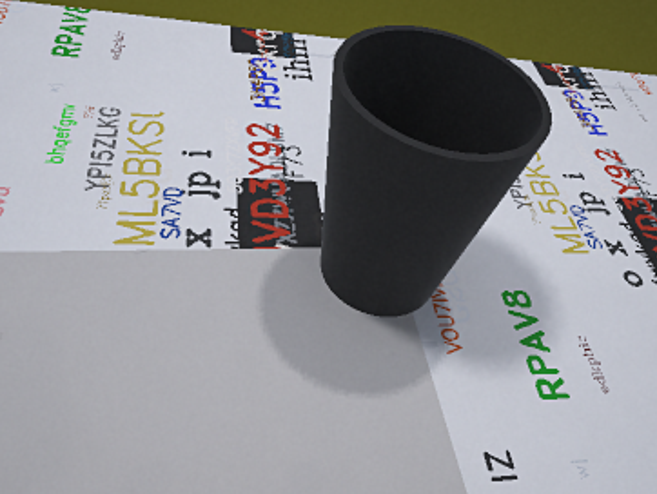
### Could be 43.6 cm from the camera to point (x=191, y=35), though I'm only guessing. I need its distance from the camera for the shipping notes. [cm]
33.2 cm

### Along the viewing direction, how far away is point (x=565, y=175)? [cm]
30.9 cm

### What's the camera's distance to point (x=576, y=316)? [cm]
24.4 cm

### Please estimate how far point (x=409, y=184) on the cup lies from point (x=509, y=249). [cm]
11.4 cm

